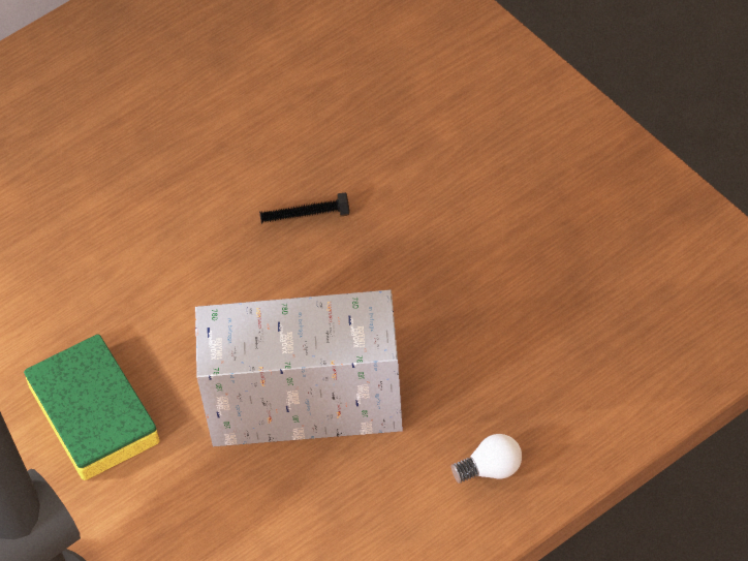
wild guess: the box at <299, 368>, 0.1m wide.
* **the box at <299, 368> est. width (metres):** 0.15
